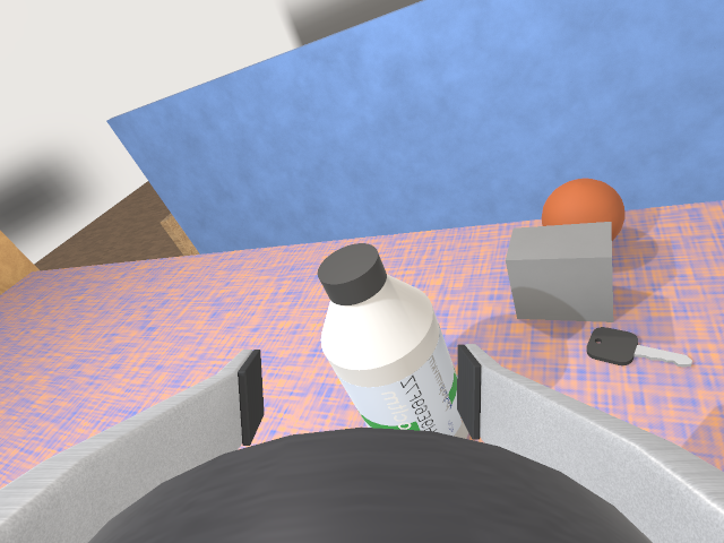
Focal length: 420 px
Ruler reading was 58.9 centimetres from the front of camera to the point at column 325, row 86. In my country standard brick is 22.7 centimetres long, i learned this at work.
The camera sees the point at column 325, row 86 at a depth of 58.9 centimetres.
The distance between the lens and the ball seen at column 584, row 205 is 23.4 centimetres.
